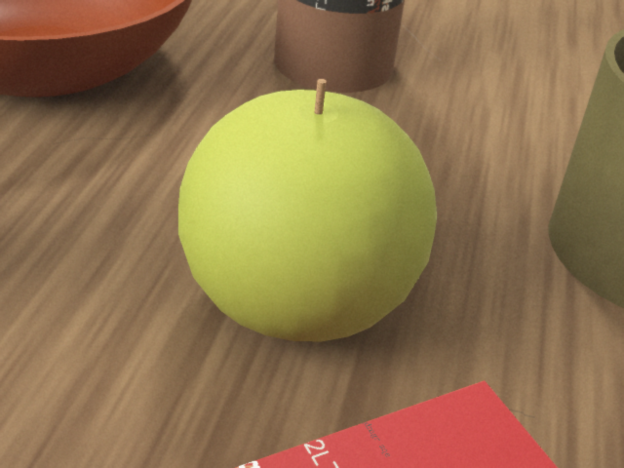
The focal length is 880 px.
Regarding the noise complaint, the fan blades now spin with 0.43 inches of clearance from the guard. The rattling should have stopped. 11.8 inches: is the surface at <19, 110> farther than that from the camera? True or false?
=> True.
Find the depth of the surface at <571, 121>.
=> 16.3 inches.
